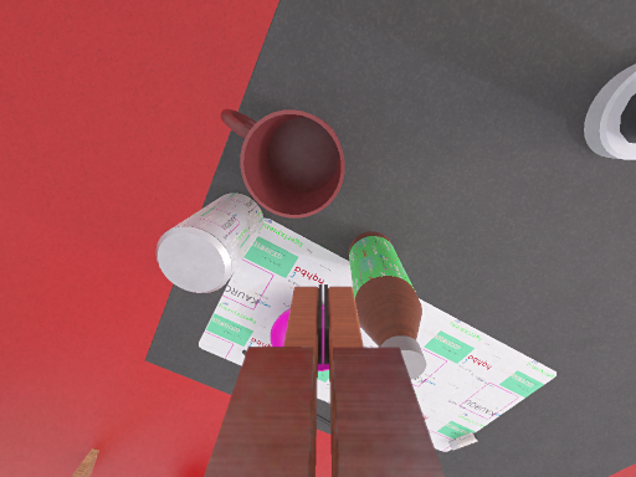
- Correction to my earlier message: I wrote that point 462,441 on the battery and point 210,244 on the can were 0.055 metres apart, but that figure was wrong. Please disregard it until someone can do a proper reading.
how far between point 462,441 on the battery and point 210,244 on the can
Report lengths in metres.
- 0.579 metres
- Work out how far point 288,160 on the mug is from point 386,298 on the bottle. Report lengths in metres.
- 0.186 metres
